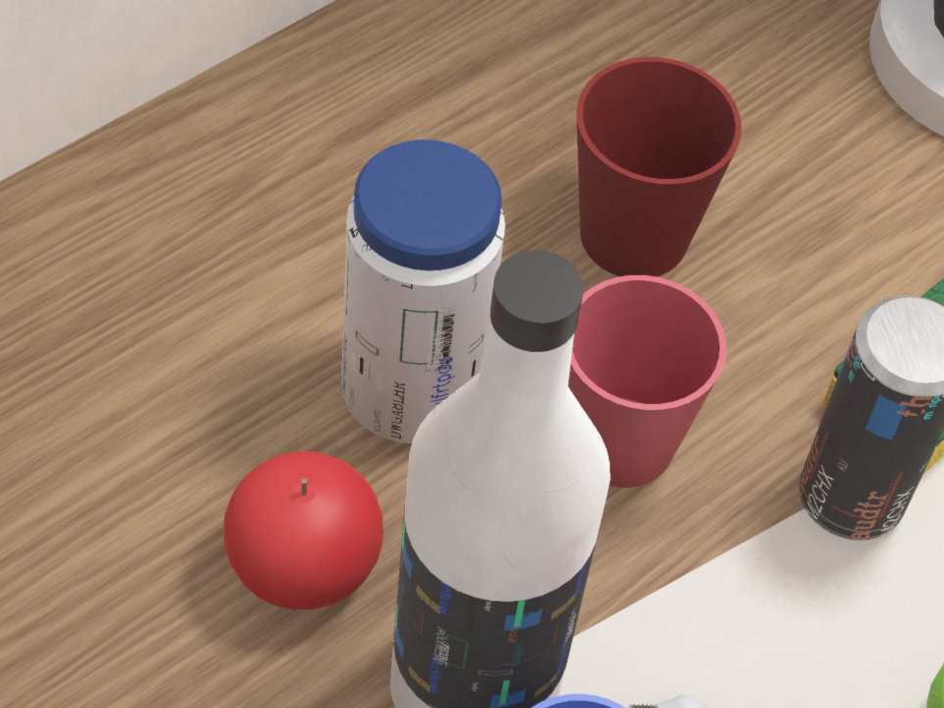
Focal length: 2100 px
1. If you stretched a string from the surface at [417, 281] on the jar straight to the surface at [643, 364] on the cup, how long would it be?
15.7 centimeters
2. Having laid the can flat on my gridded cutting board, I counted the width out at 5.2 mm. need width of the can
About 5.2 centimeters, going by the photo. Is 5.2 mm a typo?
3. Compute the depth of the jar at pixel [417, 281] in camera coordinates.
89.8 centimeters
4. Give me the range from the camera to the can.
91.6 centimeters
